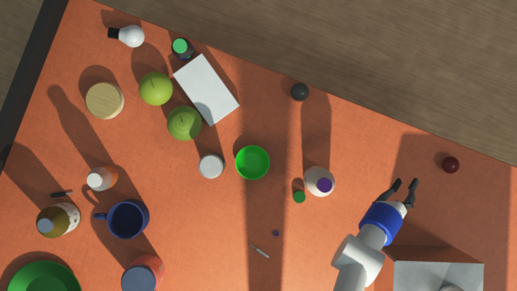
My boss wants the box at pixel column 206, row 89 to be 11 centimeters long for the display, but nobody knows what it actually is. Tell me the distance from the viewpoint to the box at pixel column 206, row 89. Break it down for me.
Physical size: about 14.5 cm
Endpoints: (187, 63), (225, 116)
Size in the image = sqrt((225 - 187)^2 + (116 - 63)^2) = 65 px
Focal length: about 770 px
Distance from the camera = focal length * physical size / size in the image = 770 * 14.5 / 65 = 171.8 cm
